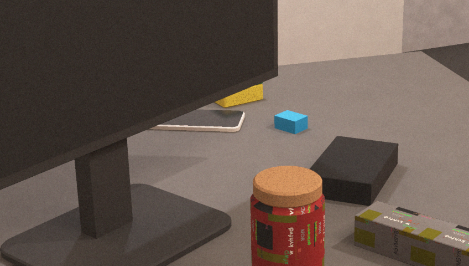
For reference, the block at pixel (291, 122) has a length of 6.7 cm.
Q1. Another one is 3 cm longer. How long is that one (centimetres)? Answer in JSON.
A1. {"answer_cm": 9.7}

